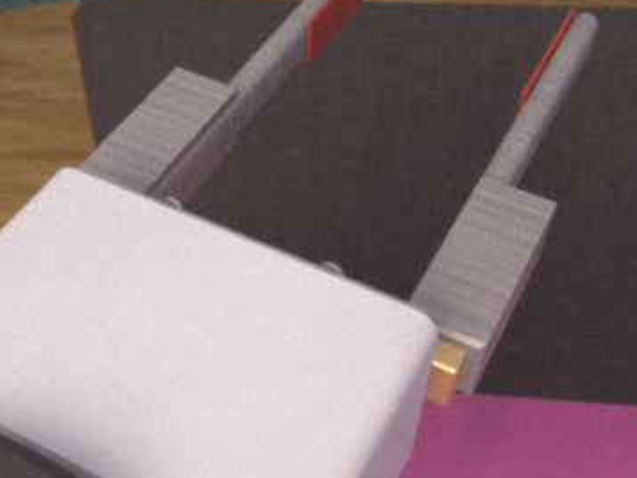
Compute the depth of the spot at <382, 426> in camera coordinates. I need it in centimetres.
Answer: 15.4 cm
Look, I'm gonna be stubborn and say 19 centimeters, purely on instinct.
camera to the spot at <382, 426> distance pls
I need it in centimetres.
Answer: 15.4 cm
